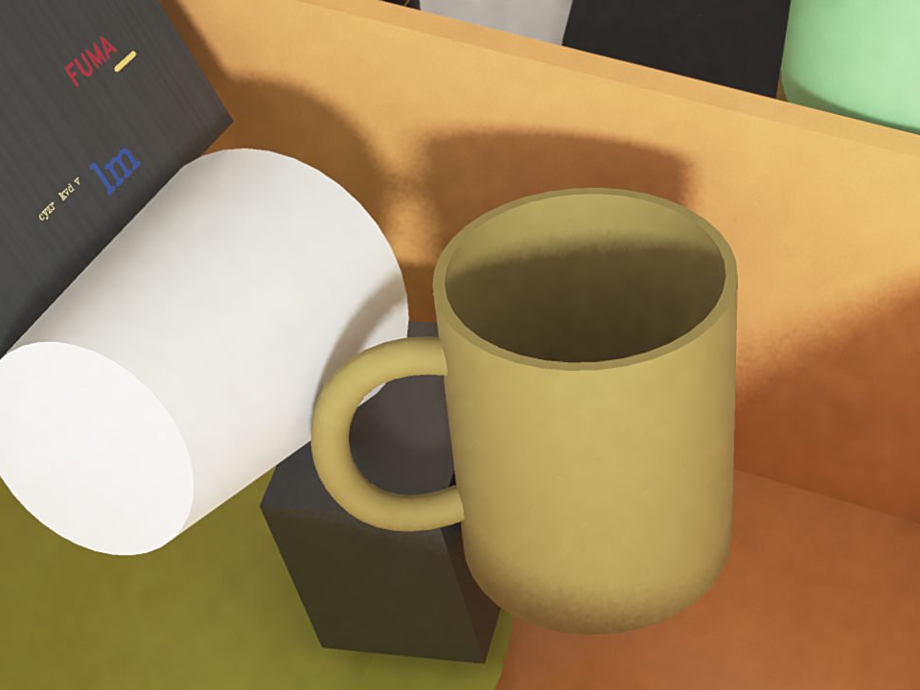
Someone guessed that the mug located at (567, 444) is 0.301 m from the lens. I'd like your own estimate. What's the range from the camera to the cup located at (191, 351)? 0.407 m
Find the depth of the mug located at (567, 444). 0.416 m
